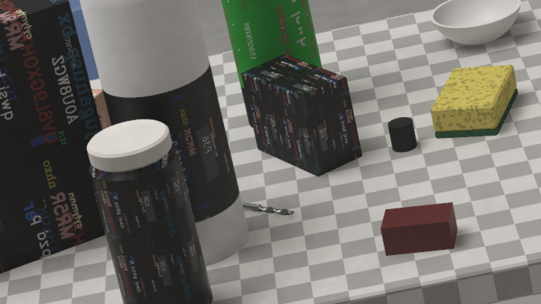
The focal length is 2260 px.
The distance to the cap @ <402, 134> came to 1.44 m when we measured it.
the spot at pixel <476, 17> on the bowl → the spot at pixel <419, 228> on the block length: 0.34 m
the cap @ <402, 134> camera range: 1.44 m
